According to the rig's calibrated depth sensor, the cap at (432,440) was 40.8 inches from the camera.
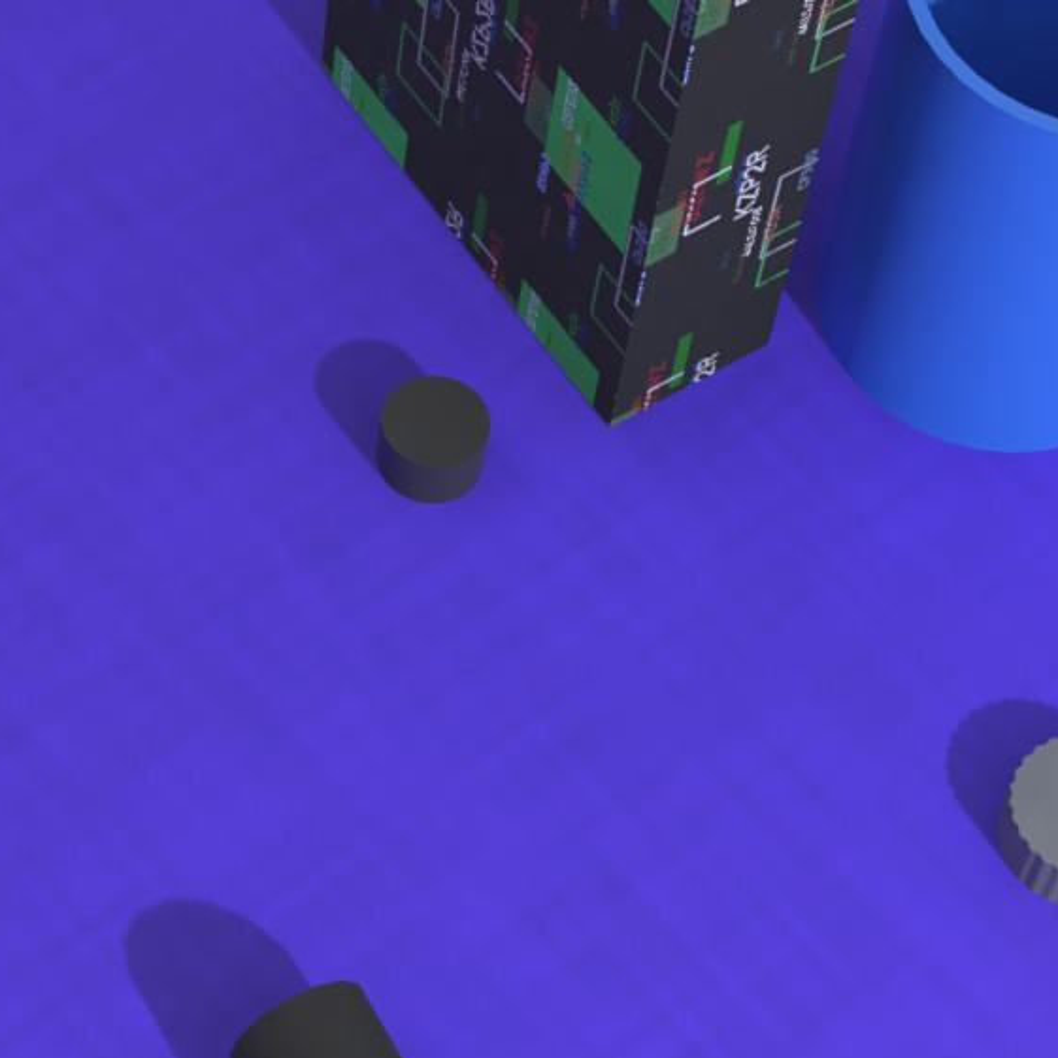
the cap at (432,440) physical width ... 1 inch.
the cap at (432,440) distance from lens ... 40.8 inches.
